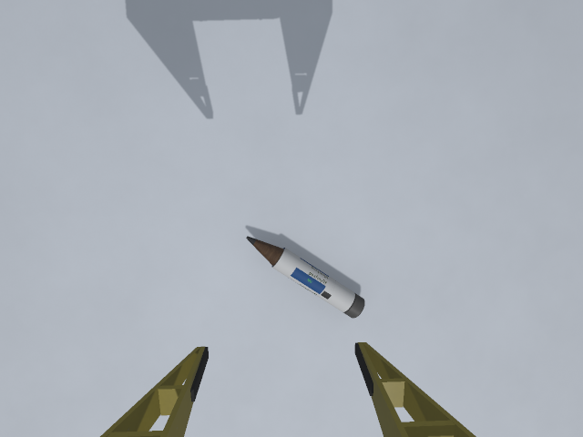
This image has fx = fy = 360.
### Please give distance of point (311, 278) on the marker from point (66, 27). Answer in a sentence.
The segment joining point (311, 278) on the marker and point (66, 27) has a length of 8.9 inches.

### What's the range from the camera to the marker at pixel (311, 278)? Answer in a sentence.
The distance between the lens and the marker at pixel (311, 278) is 9.7 inches.

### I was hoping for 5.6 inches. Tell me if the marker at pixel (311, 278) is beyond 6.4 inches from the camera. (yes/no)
yes

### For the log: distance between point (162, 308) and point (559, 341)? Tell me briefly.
Straight-line distance, point (162, 308) to point (559, 341): 12.2 inches.

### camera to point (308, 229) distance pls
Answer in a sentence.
Point (308, 229) sits 10.2 inches from the camera.

